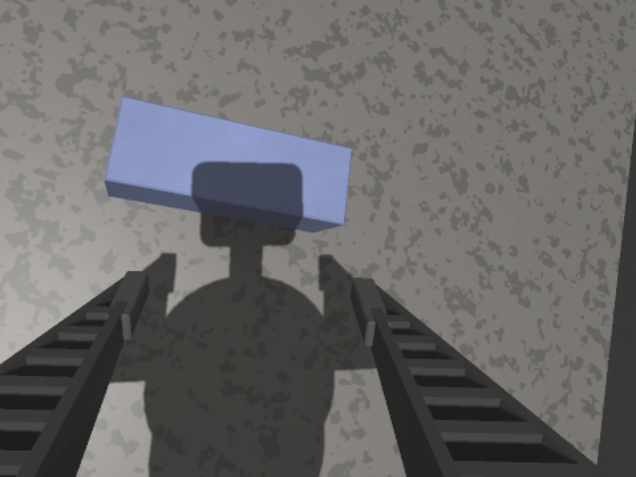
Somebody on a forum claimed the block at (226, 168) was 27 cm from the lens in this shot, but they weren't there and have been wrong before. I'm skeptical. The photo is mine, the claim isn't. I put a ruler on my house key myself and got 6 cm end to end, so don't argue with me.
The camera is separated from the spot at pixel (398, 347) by 12.3 cm.
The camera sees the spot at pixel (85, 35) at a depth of 20.1 cm.
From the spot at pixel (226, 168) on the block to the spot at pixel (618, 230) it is 25 cm.
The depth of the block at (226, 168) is 18.4 cm.
